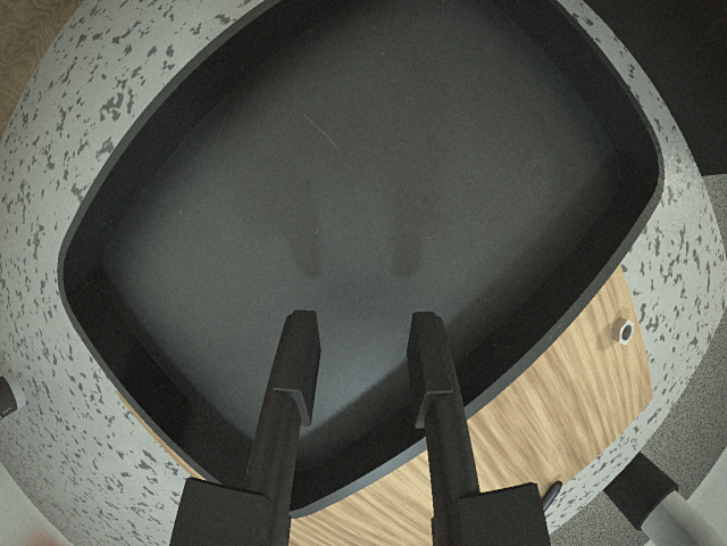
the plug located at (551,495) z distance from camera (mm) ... 160
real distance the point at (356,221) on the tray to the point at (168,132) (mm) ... 107
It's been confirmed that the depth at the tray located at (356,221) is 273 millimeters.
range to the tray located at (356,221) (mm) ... 273
